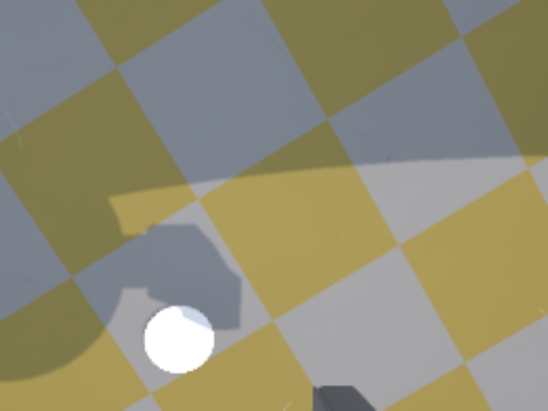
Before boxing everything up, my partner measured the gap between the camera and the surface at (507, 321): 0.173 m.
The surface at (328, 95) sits 0.153 m from the camera.
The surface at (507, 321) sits 0.173 m from the camera.
